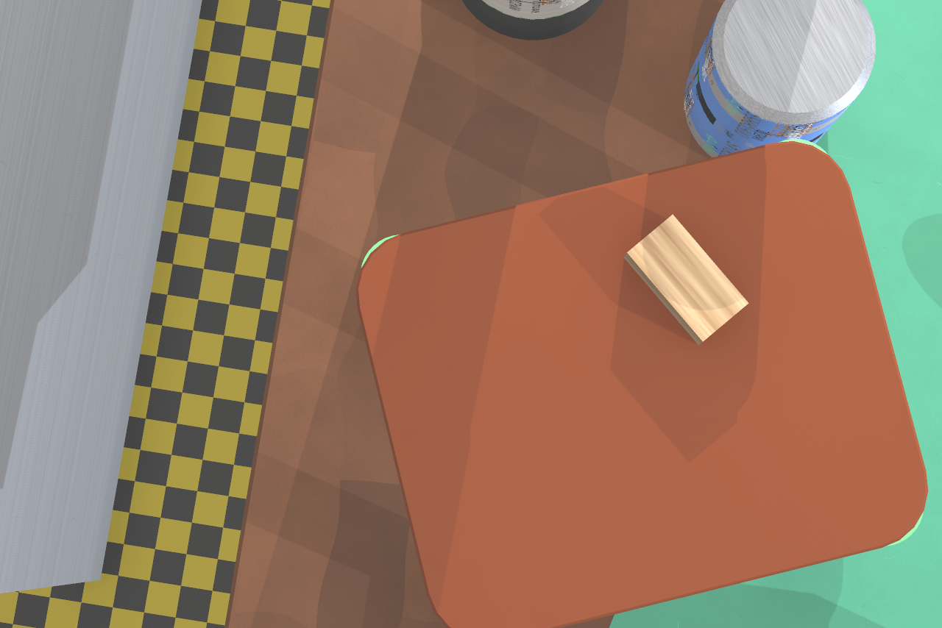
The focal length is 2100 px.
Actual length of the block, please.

0.041 m.

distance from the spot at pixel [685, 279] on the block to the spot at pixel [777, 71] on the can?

0.145 m.

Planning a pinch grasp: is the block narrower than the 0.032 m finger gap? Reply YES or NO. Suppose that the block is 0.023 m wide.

YES.

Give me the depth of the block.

0.741 m.

